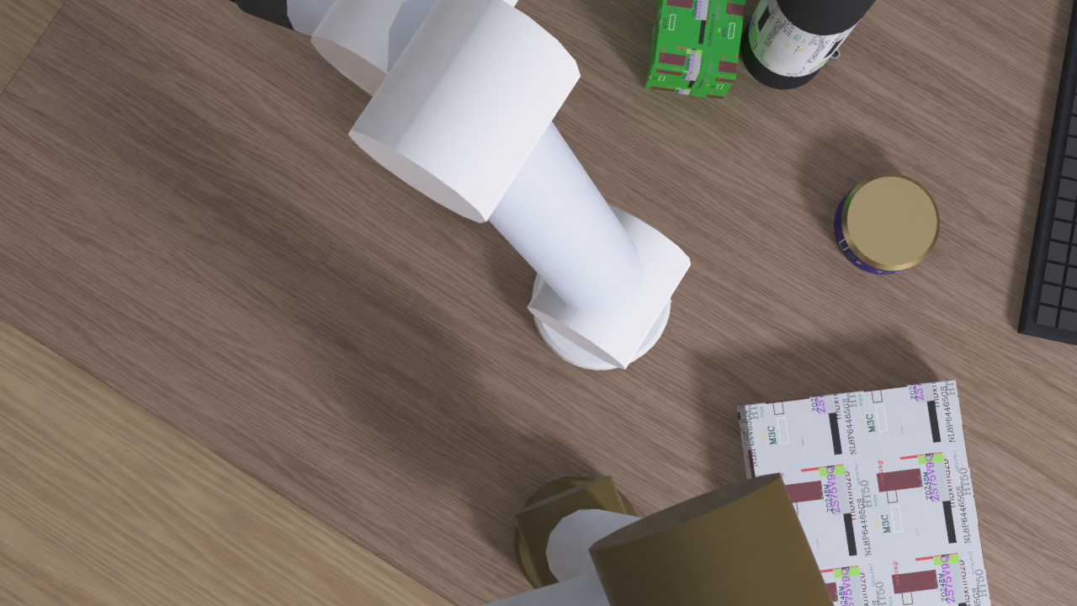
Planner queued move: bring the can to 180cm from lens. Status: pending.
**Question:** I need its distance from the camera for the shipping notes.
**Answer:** 107.8cm.

